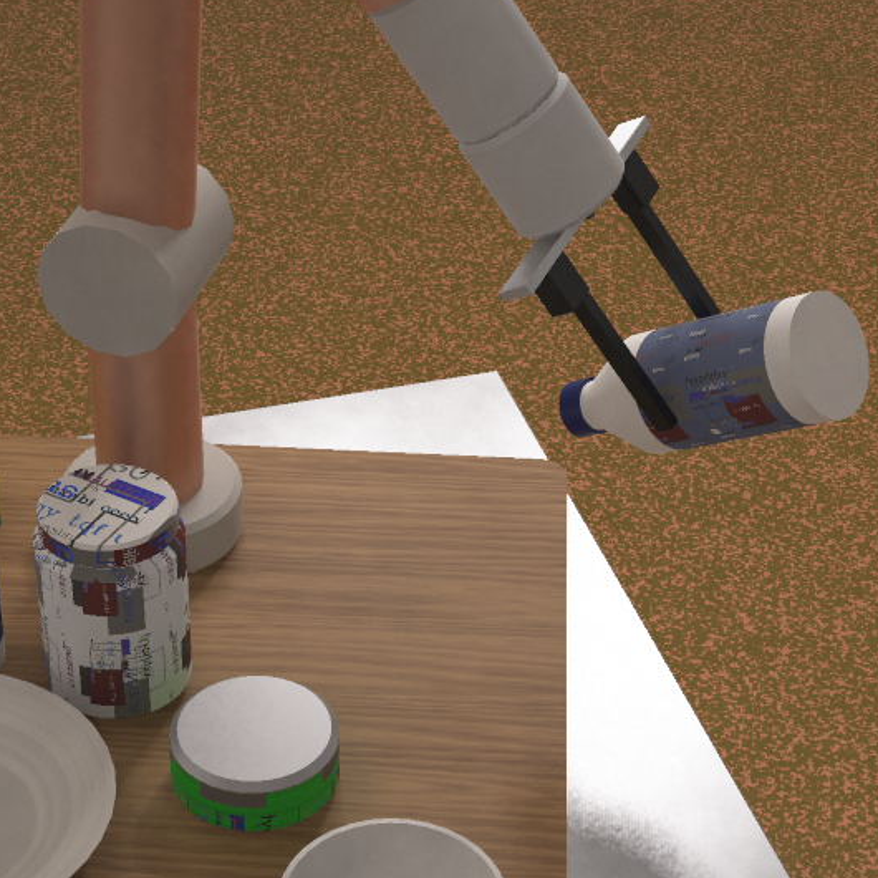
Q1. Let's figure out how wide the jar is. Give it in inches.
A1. Close to 2.9 inches.

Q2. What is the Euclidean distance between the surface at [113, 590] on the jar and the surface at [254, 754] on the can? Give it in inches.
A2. Around 4.2 inches.

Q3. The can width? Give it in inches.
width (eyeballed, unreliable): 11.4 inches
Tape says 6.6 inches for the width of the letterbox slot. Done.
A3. 3.2 inches

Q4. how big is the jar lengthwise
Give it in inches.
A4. 5.2 inches, roughly.

